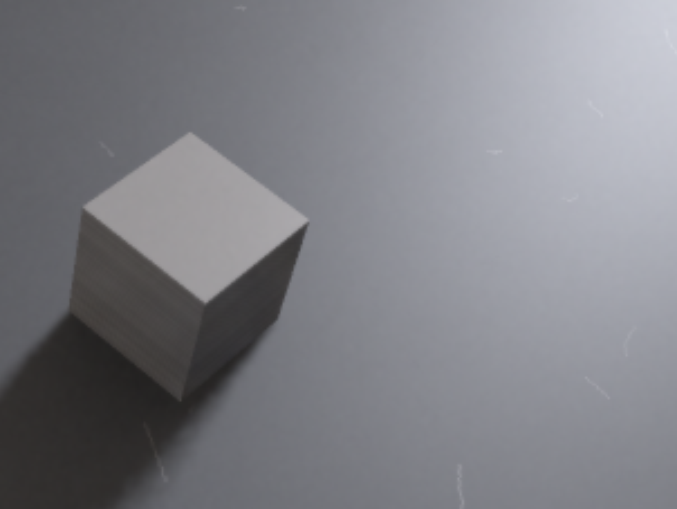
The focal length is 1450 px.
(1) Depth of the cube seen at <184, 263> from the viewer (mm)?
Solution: About 205 mm
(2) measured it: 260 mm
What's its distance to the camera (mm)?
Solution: 260 mm
